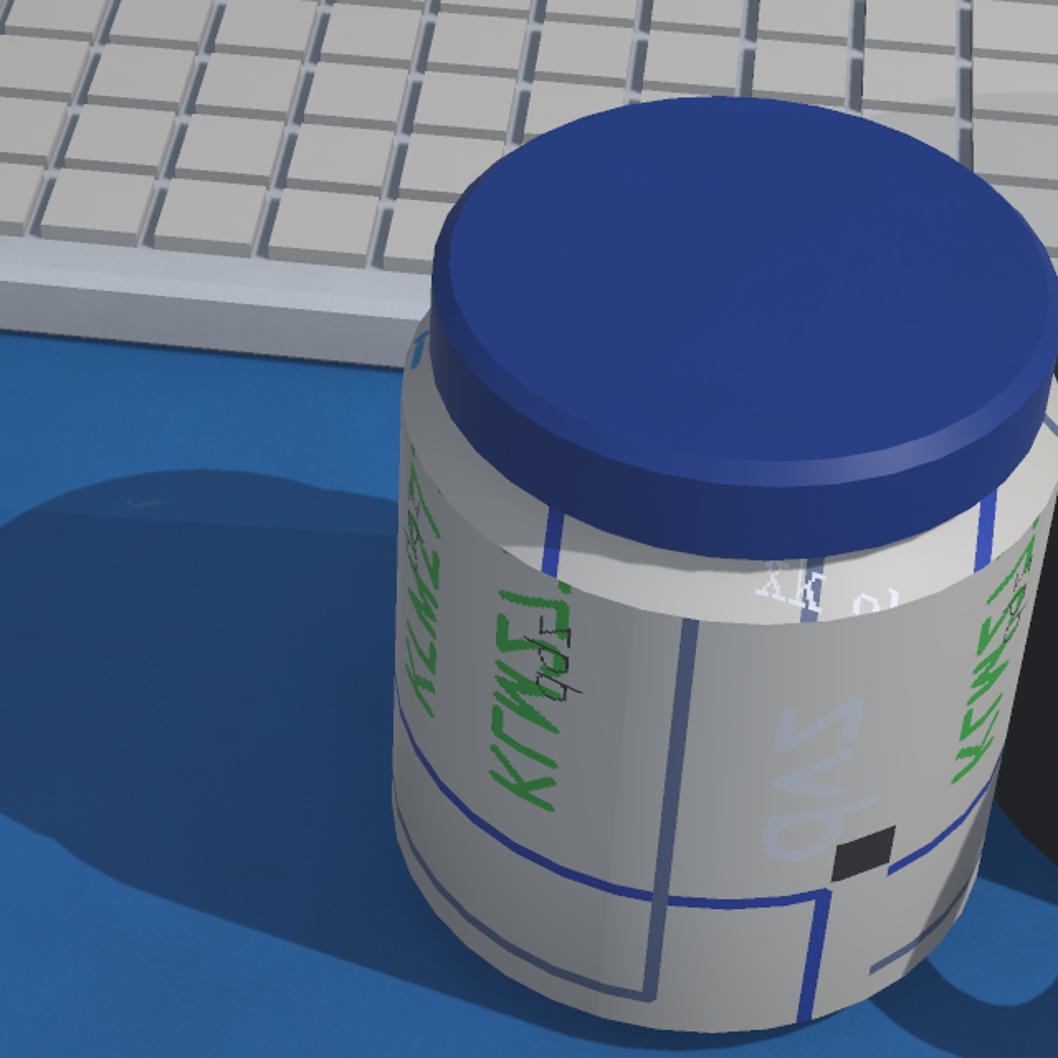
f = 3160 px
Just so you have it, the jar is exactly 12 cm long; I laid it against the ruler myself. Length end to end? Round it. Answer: It's 12 cm.
